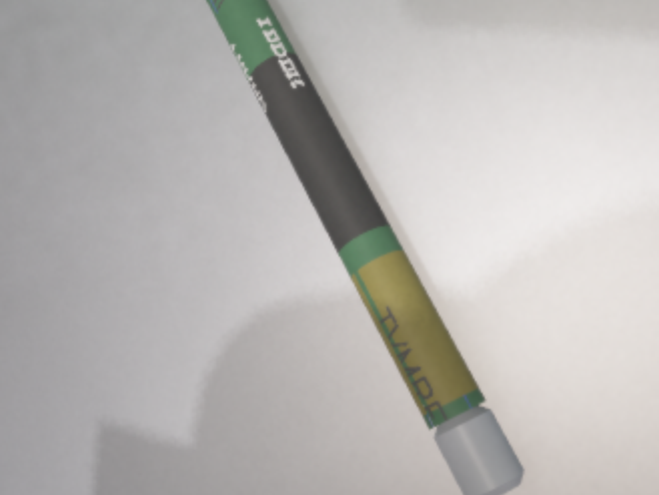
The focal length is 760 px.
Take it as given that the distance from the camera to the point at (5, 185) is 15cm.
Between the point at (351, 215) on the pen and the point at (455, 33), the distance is 3.3cm.
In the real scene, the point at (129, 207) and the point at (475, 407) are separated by 7.2cm, point to point.
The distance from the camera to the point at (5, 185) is 15cm.
